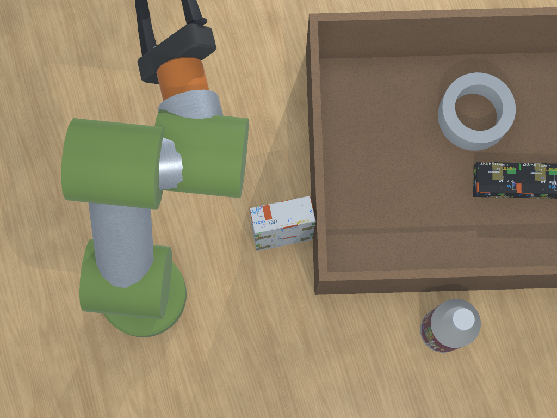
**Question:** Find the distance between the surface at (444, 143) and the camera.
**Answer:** 5.5ft.

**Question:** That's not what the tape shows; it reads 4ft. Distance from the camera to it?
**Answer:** 4ft.

